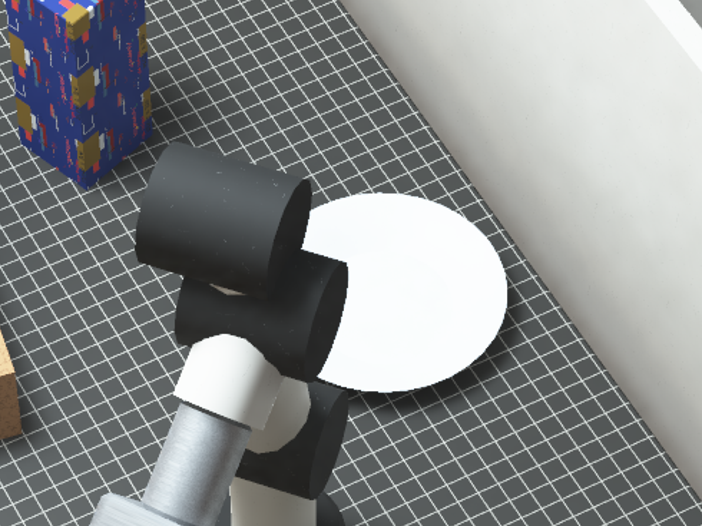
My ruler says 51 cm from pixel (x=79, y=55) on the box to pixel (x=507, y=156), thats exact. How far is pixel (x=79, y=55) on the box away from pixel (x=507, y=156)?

51 cm.

